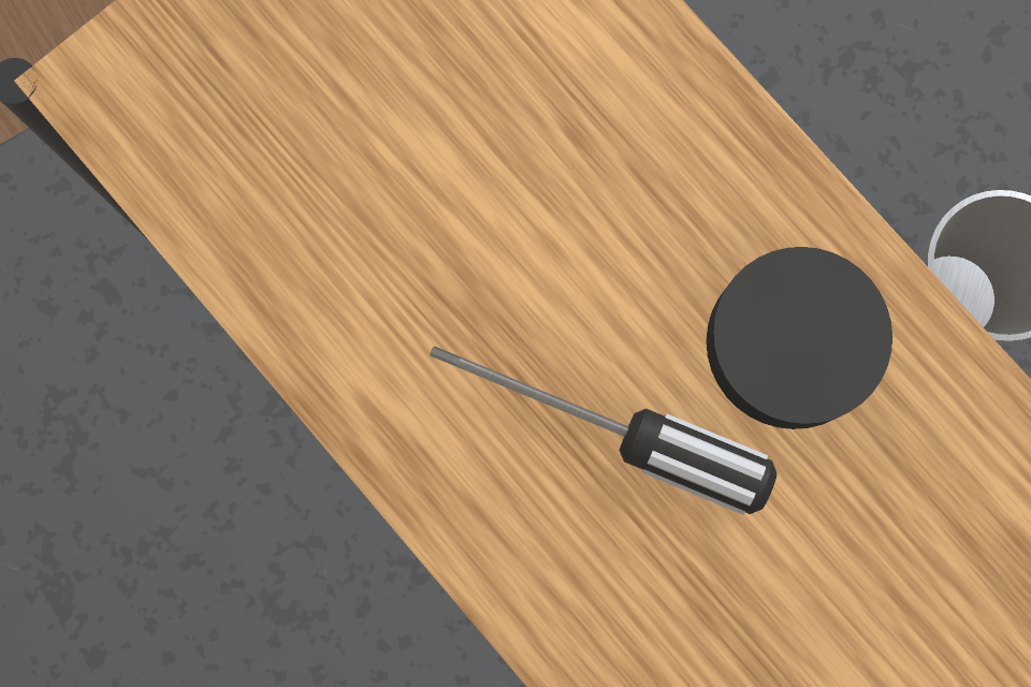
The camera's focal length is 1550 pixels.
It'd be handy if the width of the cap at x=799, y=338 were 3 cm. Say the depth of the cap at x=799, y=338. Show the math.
Actual size: about 6.2 cm
Opposite edges: (734, 404), (863, 274)
Size in pixels = sqrt((863 - 734)^2 + (404 - 274)^2) = 183 px
Distance = focal length * actual size / size in pixels = 1550 * 6.2 / 183 = 52.5 cm
